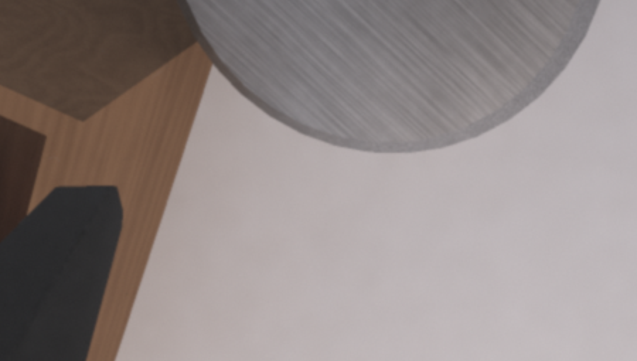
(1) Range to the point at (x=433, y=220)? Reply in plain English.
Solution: 0.22m, roughly.
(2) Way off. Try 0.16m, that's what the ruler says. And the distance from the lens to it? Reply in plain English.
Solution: I'll go with the given 0.16m.
